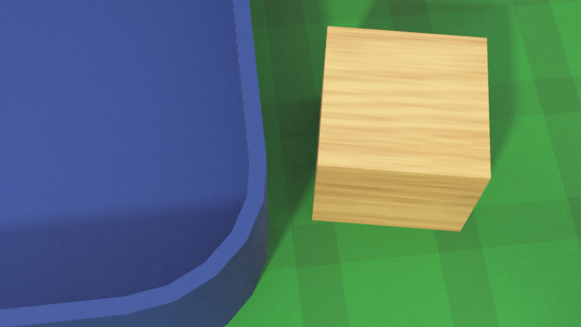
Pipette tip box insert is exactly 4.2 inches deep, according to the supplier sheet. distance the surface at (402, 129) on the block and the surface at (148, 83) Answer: 3.7 inches
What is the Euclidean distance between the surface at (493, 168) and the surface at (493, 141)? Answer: 0.4 inches
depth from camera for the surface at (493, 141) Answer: 10.5 inches
